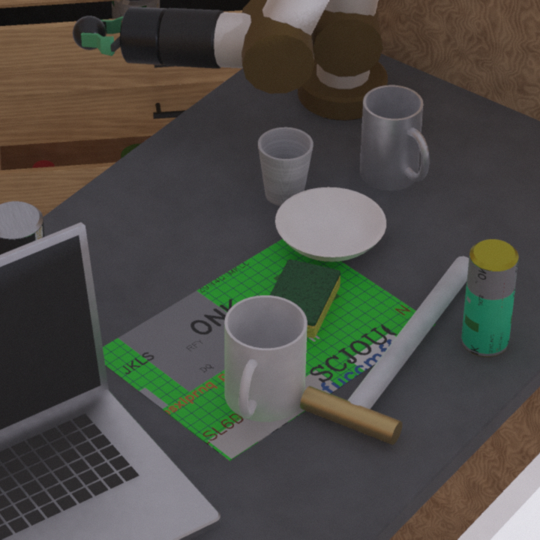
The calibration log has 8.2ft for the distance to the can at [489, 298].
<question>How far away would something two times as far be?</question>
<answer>16.4ft.</answer>
